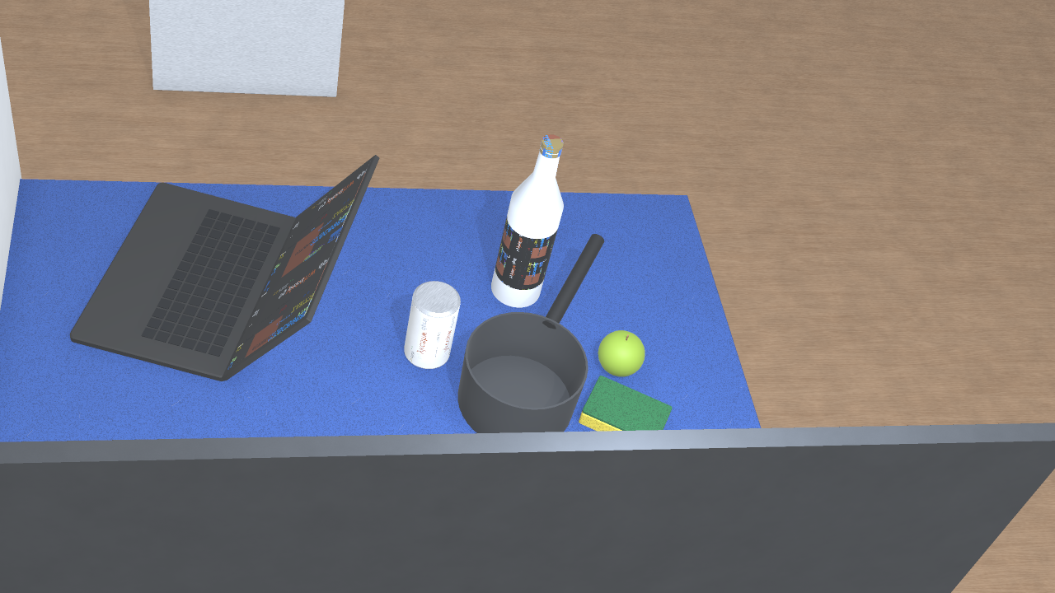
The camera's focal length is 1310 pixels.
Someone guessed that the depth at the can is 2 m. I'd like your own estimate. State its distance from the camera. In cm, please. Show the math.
True size: about 6.3 cm
Edge pixels: (409, 320), (454, 329)
Apparent size = sqrt((454 - 409)^2 + (329 - 320)^2) = 46 px
Depth = focal length * true size / apparent size = 1310 * 6.3 / 46 = 179.4 cm
